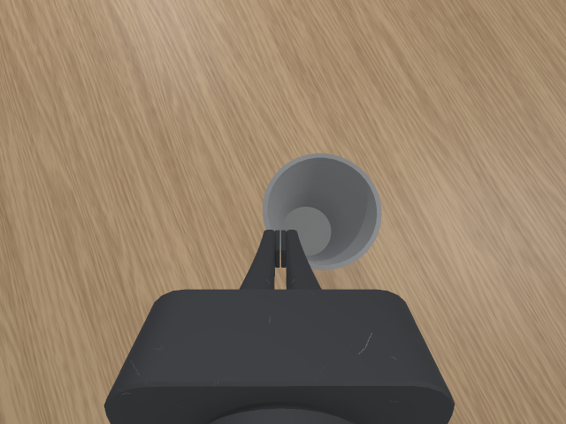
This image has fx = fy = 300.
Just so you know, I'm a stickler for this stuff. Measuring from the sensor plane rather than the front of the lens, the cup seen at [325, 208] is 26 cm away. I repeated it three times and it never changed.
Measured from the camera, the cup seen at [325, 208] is 26 cm away.
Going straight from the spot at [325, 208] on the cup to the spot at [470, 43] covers 25 cm.
